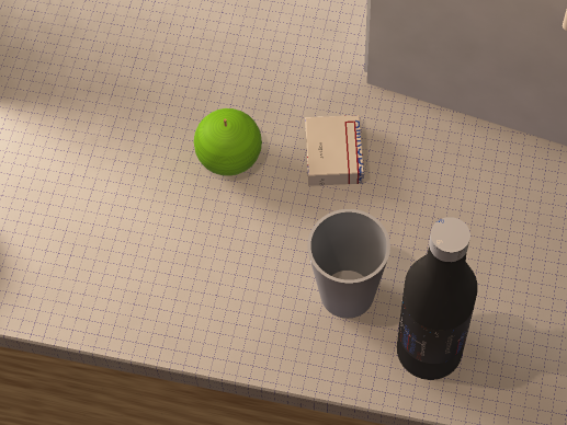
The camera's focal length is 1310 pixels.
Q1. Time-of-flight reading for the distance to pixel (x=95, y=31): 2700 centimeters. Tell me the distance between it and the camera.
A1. That 2700 centimeters doesn't fit this picture. I'd estimate 137.8 centimeters.

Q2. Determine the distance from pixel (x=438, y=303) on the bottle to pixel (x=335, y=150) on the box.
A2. Roughly 27.1 centimeters.

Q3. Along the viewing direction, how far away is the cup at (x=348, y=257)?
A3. Roughly 121.6 centimeters.

